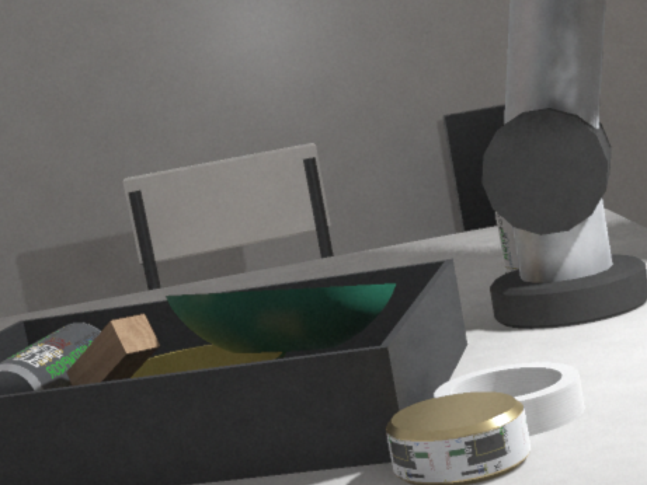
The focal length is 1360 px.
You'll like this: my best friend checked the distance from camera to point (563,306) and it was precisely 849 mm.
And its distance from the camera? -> 849 mm
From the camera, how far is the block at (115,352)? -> 710 mm
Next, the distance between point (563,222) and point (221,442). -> 295 mm
